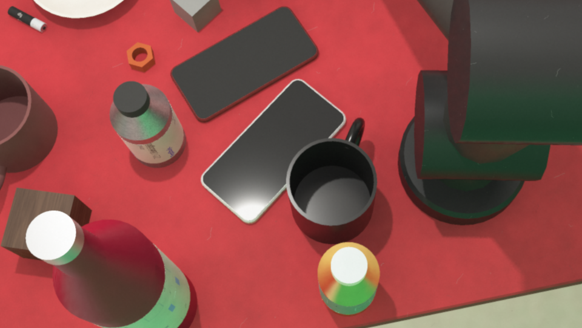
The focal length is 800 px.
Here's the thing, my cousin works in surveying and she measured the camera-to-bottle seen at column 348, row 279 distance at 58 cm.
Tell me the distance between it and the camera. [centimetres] 58 cm.
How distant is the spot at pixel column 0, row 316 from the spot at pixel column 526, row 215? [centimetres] 46.2 cm.
